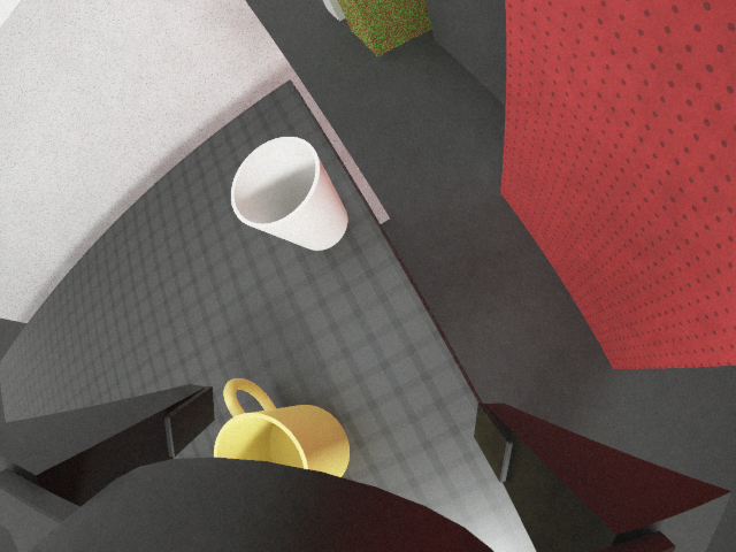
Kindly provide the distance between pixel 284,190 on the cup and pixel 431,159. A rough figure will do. Somewhere around 96 cm.
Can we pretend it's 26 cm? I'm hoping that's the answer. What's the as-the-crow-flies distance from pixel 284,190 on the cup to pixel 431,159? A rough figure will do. approx 96 cm
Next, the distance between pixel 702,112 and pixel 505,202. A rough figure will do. About 85 cm, straight-line.
